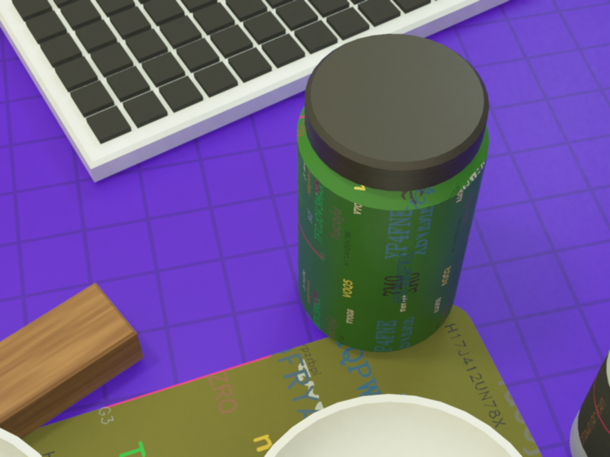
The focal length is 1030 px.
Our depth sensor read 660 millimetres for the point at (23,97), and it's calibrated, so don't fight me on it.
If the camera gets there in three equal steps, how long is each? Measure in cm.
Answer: 22 cm.
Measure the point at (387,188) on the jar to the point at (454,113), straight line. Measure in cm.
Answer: 4.3 cm.
